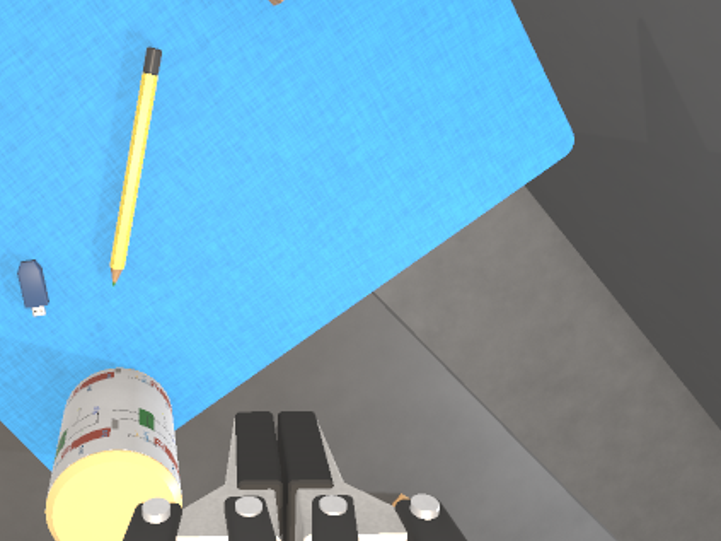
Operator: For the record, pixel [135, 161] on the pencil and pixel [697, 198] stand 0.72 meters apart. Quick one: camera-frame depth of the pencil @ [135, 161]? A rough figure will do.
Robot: ~0.38 meters.
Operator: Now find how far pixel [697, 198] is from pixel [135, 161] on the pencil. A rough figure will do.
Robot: 0.72 meters.
